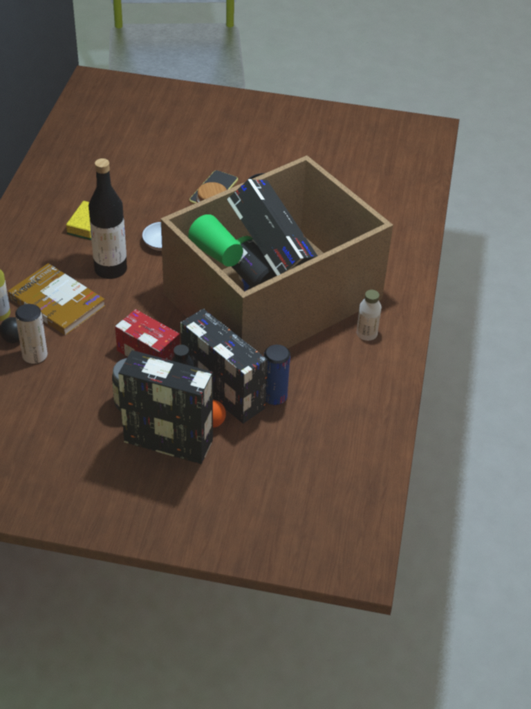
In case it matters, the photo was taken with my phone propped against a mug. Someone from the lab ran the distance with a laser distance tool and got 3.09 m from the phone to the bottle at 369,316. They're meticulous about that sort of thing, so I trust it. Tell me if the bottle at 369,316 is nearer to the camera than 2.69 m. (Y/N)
N

